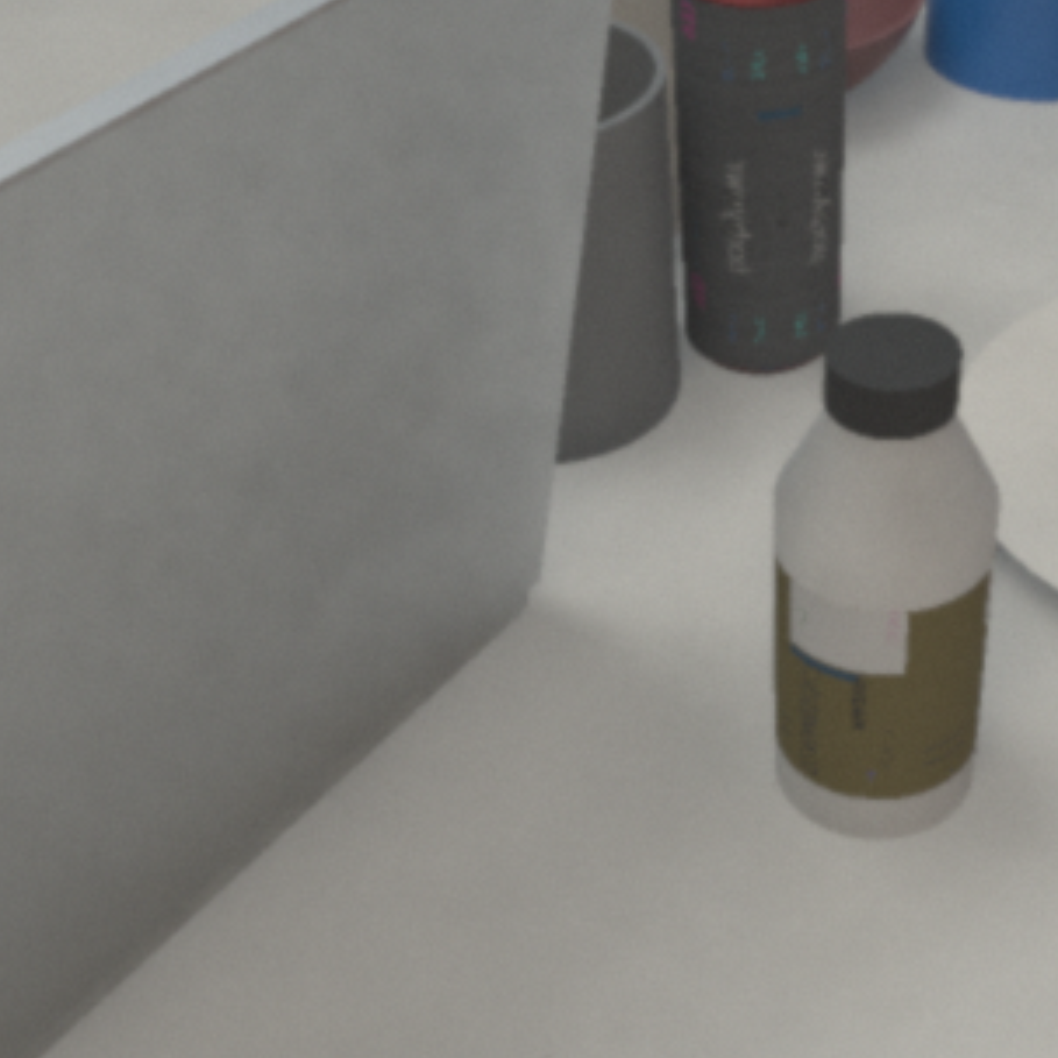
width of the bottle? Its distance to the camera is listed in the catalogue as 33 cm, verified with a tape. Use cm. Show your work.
Distance from the camera = 33.0 cm, as given
Endpoints: (776, 574), (993, 574)
Apparent size = 993 − 776 = 217 px
Focal length ≈ 1850 px
Real size = distance from the camera × apparent size ÷ focal length = 33.0 × 217 ÷ 1850 = 3.9 cm
